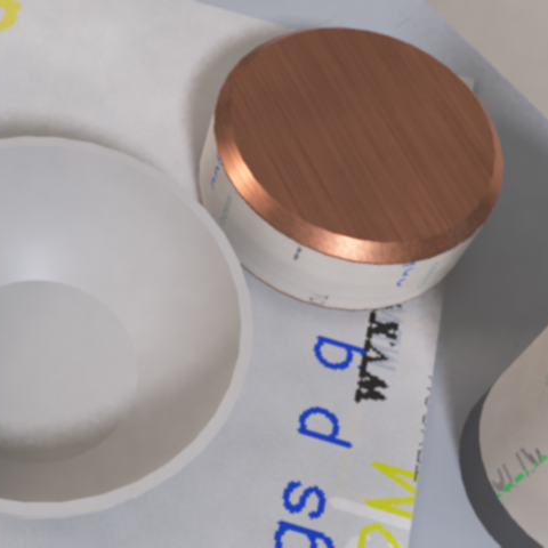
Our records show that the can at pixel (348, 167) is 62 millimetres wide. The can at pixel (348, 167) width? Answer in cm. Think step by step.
True size = 6.2 cm (given)
Answer: 6.2 cm
